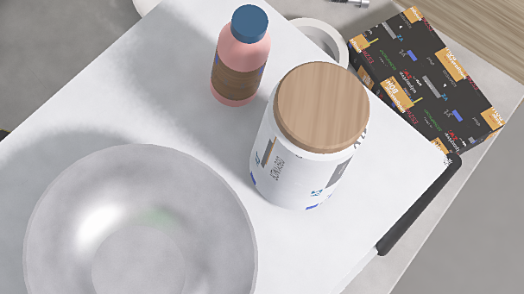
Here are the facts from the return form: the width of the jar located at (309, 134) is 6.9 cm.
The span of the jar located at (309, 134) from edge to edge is 6.9 cm.
